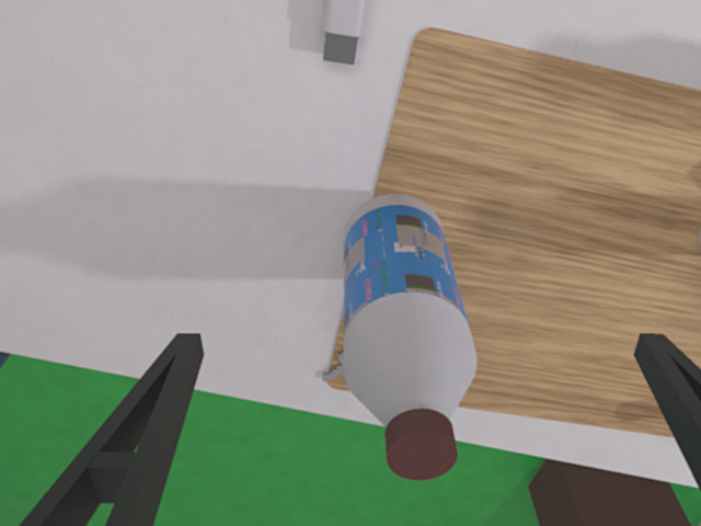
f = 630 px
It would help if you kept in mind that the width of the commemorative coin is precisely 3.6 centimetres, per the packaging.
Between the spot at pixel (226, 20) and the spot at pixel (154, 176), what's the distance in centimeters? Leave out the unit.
10.6
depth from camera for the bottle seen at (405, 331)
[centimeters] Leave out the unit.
28.6
